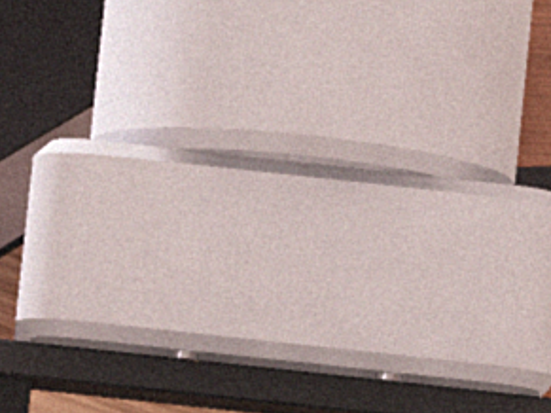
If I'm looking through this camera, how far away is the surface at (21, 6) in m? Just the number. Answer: 1.717
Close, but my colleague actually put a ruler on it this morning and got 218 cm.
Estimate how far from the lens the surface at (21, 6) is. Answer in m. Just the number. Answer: 2.18
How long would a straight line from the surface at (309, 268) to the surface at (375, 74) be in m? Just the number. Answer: 0.043
